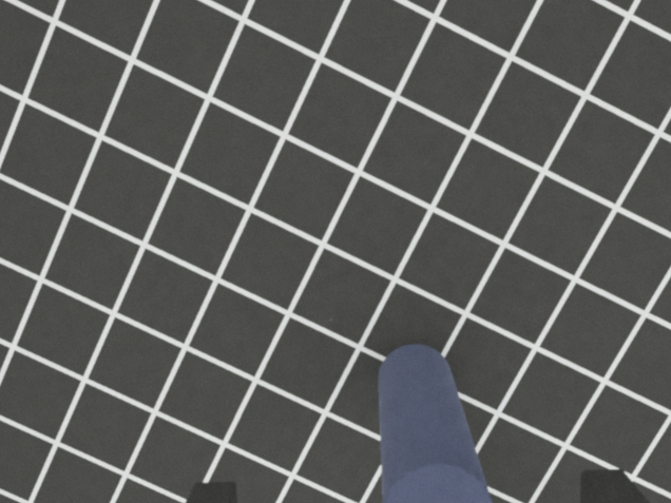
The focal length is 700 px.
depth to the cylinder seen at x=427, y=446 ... 179 millimeters.
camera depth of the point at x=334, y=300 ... 253 millimeters.
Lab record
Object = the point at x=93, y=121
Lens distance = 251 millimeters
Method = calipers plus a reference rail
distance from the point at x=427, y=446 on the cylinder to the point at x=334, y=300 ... 87 millimeters.
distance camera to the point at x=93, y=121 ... 251 millimeters.
